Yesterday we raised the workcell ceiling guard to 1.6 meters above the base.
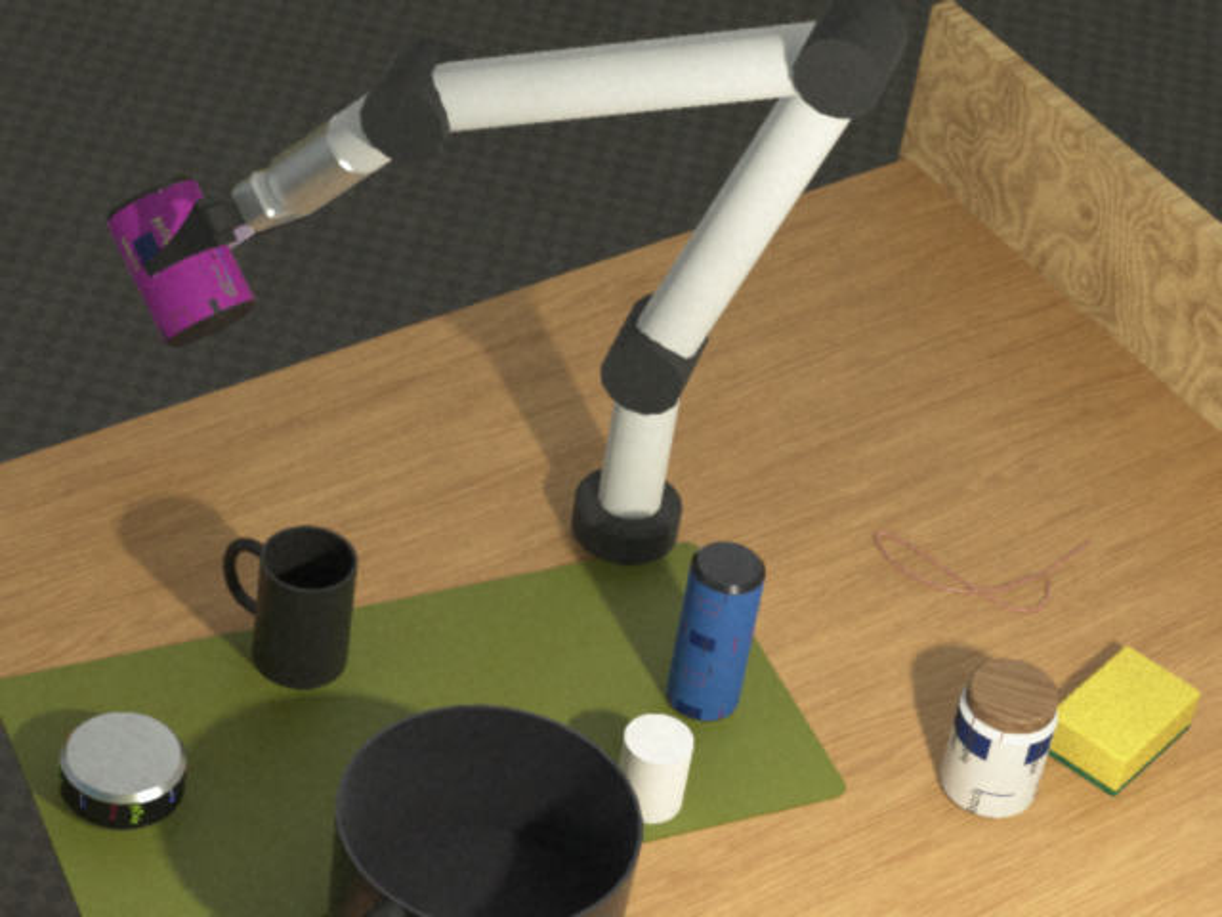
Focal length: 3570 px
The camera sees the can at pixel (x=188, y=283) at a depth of 2.64 meters.
